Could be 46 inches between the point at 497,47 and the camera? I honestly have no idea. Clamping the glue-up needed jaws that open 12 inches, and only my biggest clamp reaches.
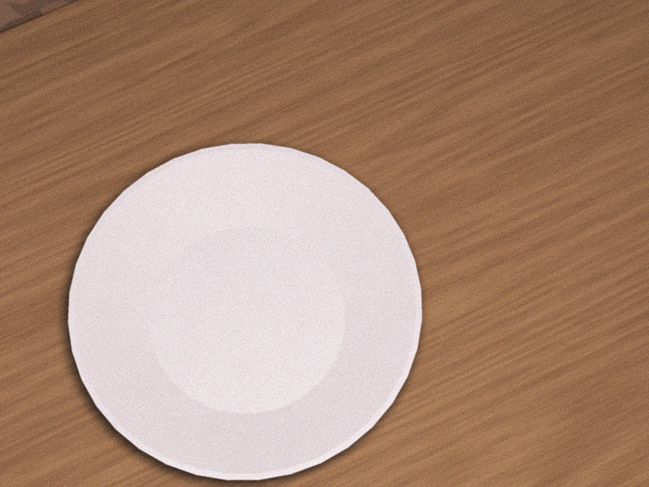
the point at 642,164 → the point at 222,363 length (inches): 10
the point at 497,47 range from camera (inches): 38
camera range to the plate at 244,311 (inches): 36
